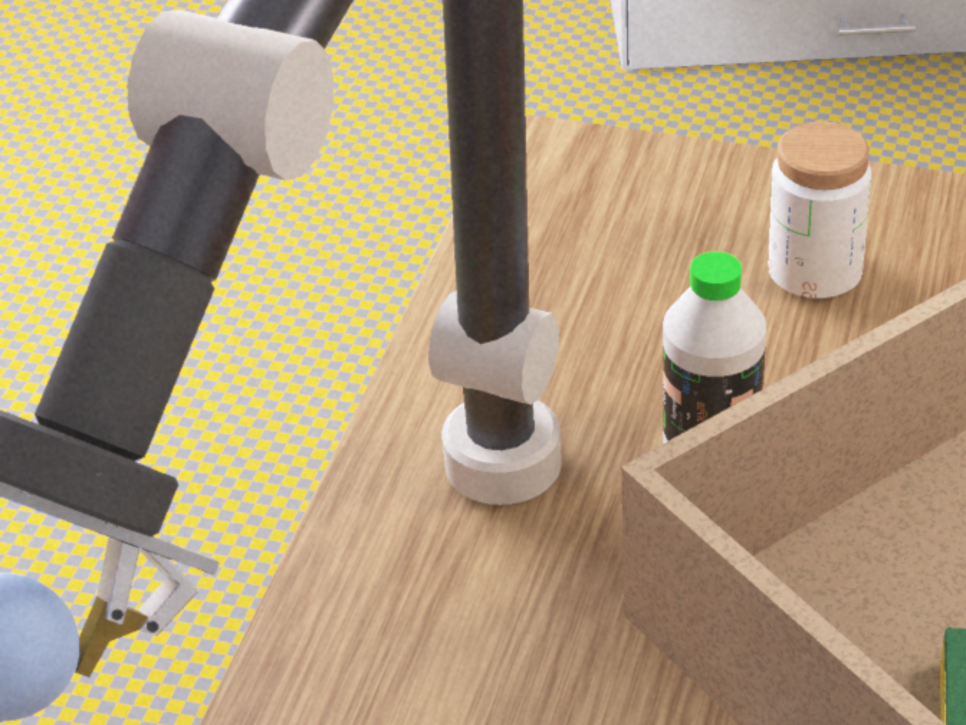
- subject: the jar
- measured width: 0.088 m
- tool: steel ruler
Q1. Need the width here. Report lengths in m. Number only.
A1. 0.088

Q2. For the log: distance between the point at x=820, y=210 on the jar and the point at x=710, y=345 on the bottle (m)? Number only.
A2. 0.254

